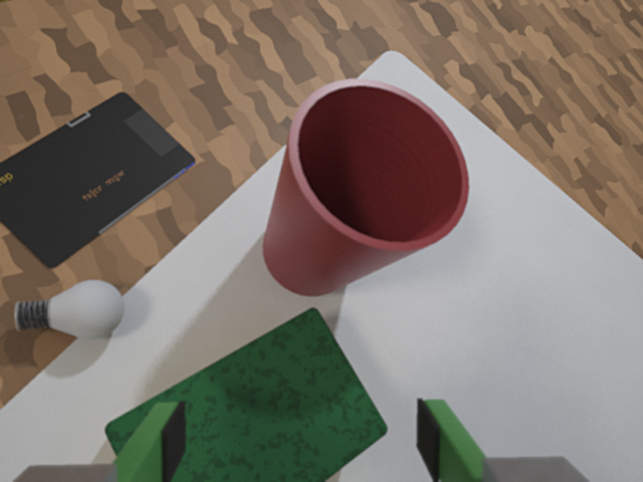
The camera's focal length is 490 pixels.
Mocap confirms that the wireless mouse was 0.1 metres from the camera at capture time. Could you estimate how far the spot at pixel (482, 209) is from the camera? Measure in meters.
0.3 metres
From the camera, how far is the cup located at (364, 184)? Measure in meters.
0.23 metres
